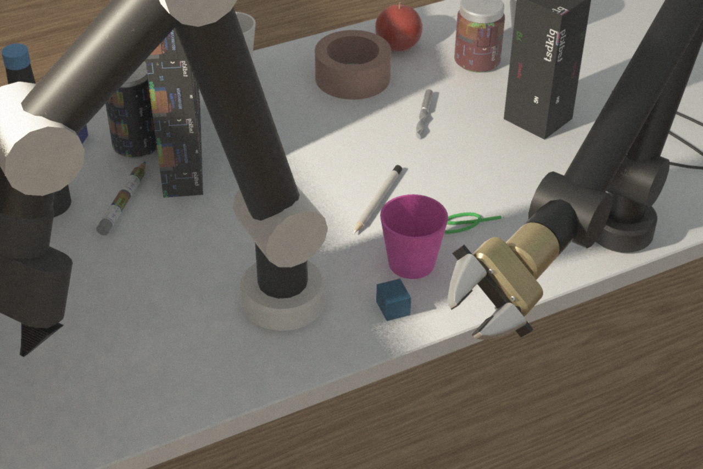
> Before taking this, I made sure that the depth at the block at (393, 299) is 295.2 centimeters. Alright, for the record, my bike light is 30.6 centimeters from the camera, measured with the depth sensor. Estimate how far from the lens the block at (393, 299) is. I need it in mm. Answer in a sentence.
The answer is 2952 millimetres.
